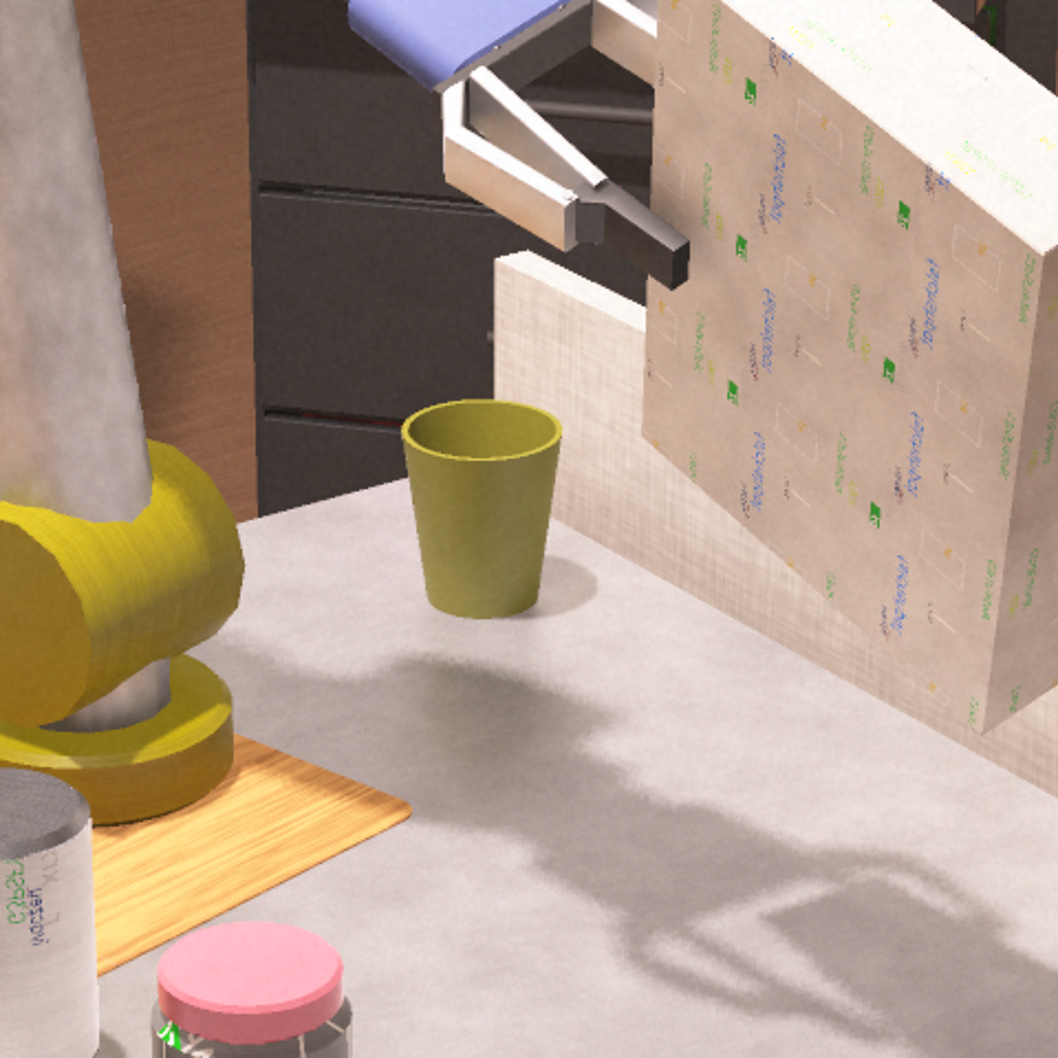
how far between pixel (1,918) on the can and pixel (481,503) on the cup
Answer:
0.48 m
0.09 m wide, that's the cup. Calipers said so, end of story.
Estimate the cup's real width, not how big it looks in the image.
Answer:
0.09 m
